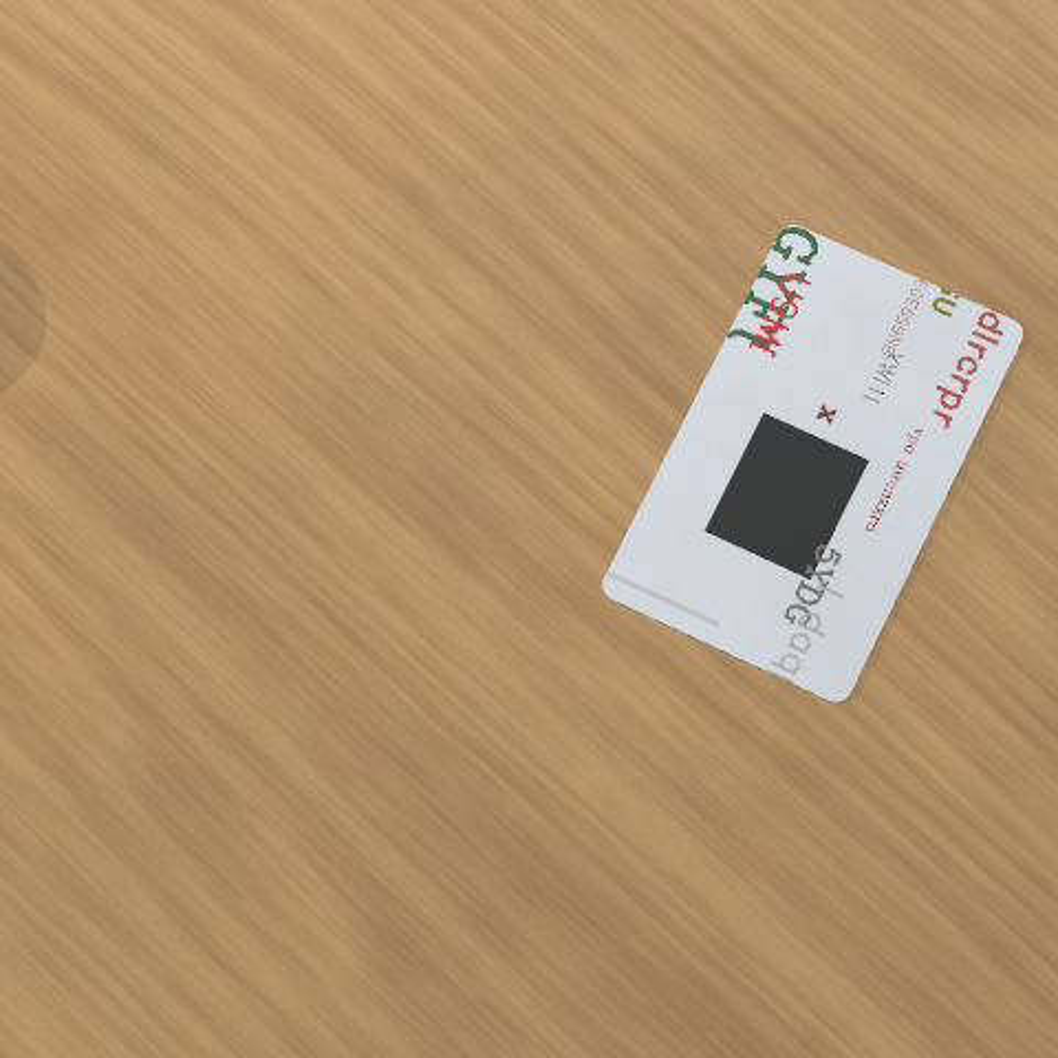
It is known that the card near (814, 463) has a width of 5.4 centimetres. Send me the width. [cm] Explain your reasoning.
True span ≈ 5.4 cm (given)
No estimate is needed, so the answer is 5.4 cm.
